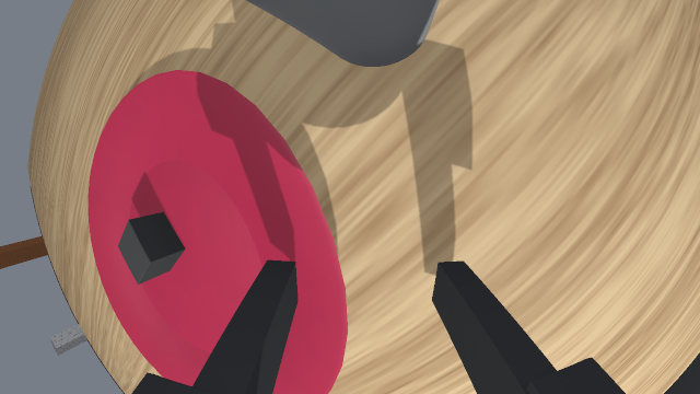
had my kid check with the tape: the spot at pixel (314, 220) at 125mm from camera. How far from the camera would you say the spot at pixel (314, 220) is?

125mm from the camera.

